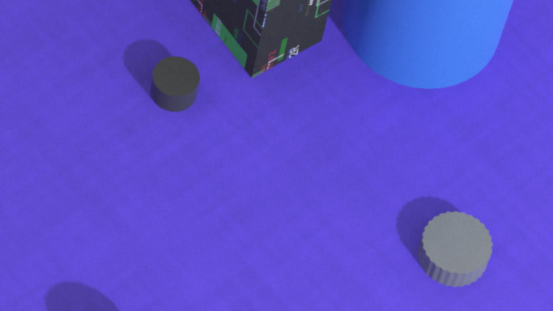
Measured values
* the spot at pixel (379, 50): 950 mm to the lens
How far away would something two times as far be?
1900 mm.
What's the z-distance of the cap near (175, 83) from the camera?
~937 mm.
